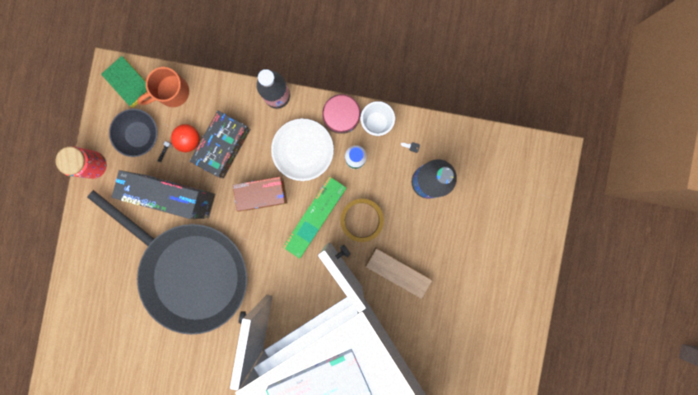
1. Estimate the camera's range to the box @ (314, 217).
1.66 meters.
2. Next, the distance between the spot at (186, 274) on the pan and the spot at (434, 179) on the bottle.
0.61 meters.
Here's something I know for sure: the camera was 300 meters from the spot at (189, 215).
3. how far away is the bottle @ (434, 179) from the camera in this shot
1.45 meters.
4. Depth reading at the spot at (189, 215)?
Roughly 1.5 meters. The 300 meters figure must have the wrong number or unit.
